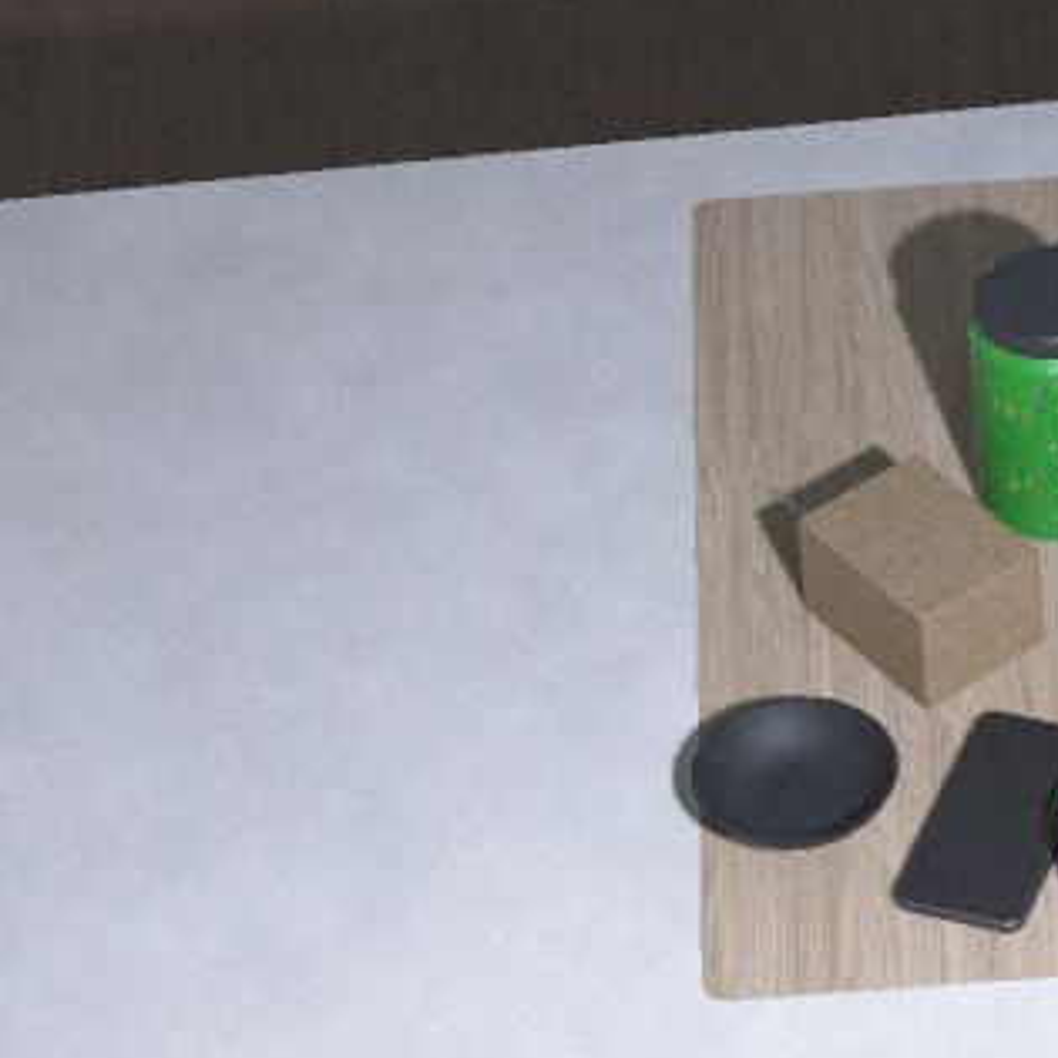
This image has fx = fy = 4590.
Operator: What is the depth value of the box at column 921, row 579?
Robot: 2.39 metres
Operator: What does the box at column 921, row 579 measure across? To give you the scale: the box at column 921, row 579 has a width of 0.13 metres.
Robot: 0.13 metres
